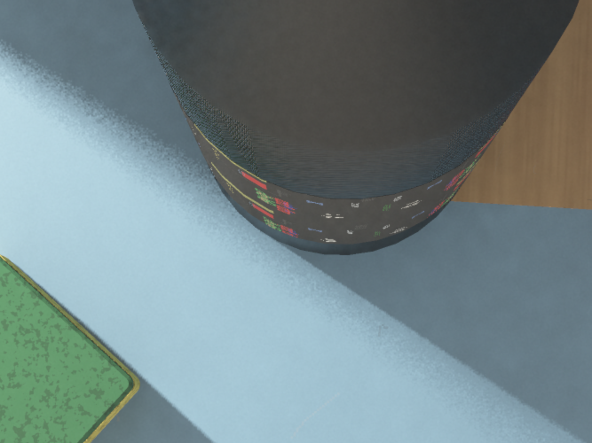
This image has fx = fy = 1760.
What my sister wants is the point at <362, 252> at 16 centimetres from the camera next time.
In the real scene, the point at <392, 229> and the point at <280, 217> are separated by 4 centimetres, point to point.
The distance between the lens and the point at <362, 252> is 54 centimetres.
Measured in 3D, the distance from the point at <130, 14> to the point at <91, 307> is 9 centimetres.
